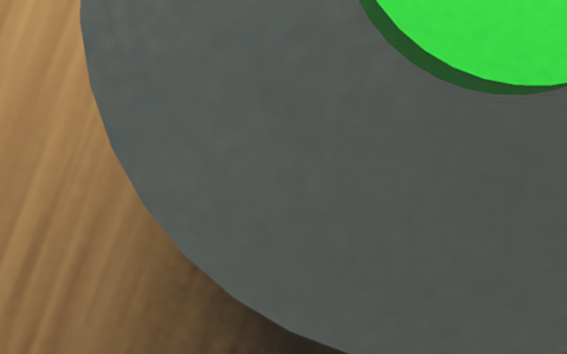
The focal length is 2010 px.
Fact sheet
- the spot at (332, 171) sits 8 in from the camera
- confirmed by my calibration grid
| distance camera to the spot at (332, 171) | 8 in |
